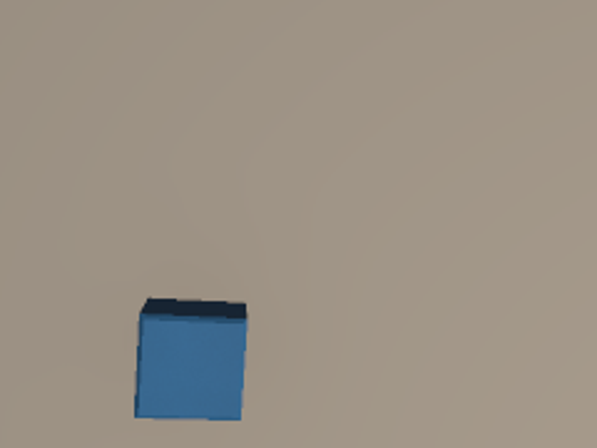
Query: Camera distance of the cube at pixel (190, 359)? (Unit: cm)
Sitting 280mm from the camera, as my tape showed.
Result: 28
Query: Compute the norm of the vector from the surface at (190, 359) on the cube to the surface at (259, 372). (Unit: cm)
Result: 4.5
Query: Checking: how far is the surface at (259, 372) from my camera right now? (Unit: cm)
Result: 31.8
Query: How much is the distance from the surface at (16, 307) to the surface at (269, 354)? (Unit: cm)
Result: 9.2
